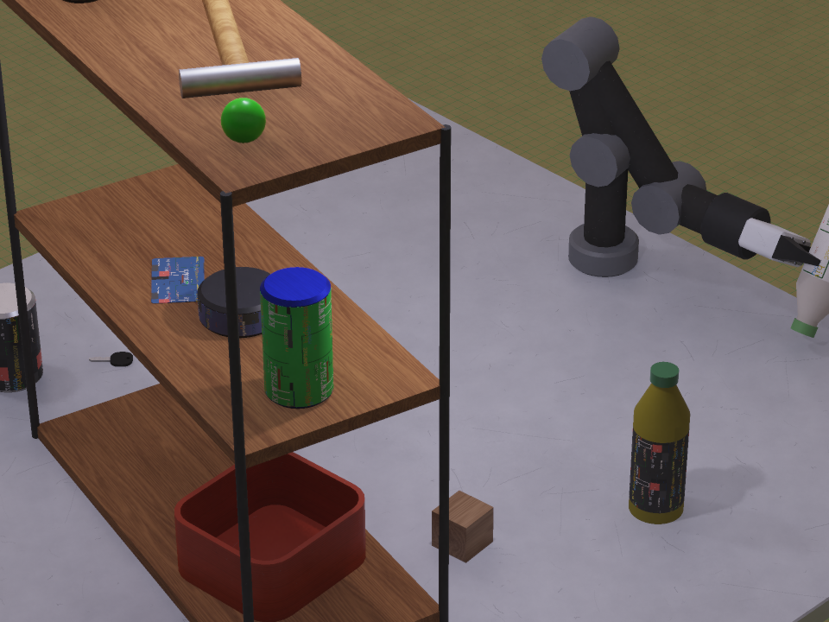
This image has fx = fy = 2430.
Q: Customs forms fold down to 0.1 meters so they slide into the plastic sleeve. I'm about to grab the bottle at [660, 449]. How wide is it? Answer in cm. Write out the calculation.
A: Distance from the camera ≈ 258.0 cm
Edges: (632, 441), (688, 444)
Apparent size = √((688 − 632)² + (444 − 441)²) = 56 px
Physical size = distance from the camera × apparent size ÷ focal length = 258.0 × 56 ÷ 2430 = 5.9 cm
